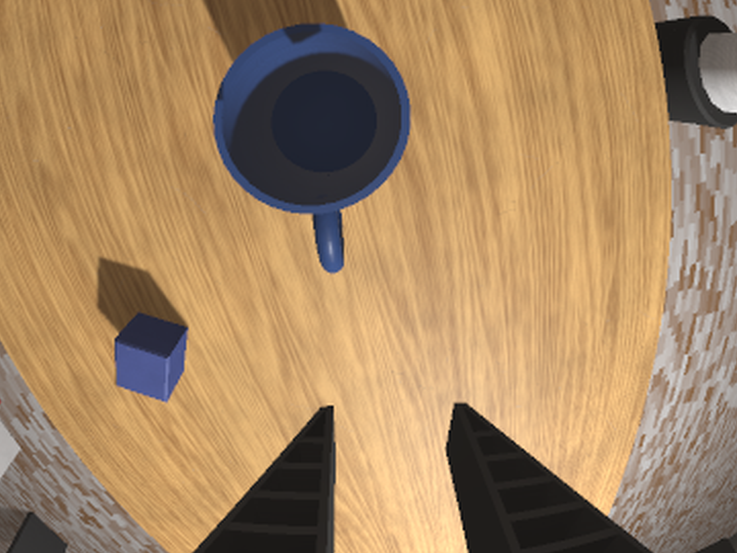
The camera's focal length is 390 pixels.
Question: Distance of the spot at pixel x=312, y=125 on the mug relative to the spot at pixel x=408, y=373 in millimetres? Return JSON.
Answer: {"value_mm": 182}

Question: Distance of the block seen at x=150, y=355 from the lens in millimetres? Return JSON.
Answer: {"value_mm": 218}

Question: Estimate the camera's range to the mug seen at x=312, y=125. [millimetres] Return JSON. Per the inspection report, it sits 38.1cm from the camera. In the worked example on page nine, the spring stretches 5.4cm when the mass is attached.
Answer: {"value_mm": 381}

